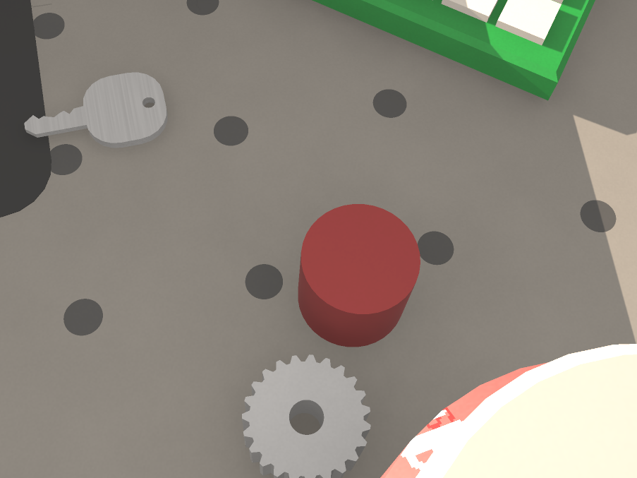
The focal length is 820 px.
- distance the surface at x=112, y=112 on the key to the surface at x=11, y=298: 66 mm
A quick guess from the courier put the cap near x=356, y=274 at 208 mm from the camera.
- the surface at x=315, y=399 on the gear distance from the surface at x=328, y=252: 38 mm
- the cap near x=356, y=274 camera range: 212 mm
